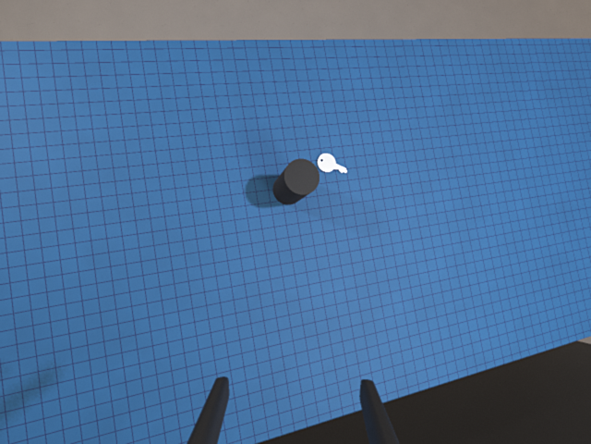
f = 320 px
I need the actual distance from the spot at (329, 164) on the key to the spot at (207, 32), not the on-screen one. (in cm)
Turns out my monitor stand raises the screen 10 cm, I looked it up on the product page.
Approximately 105 cm.
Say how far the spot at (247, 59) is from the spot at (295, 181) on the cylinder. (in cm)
The distance is about 20 cm.
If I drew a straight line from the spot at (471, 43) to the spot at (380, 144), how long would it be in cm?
They're about 25 cm apart.
